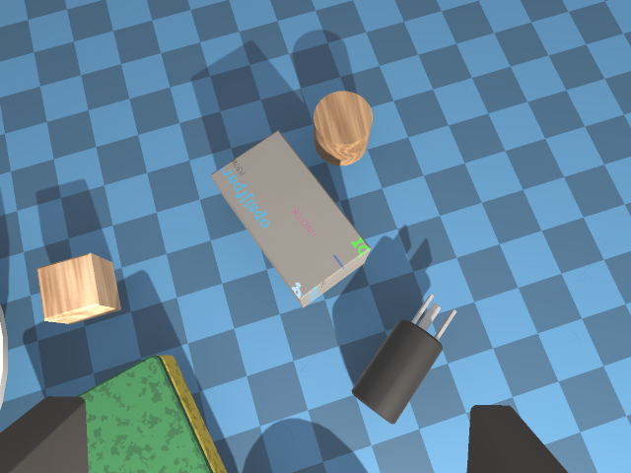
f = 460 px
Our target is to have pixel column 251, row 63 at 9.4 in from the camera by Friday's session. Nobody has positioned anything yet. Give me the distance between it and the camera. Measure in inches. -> I'd say 11 in.
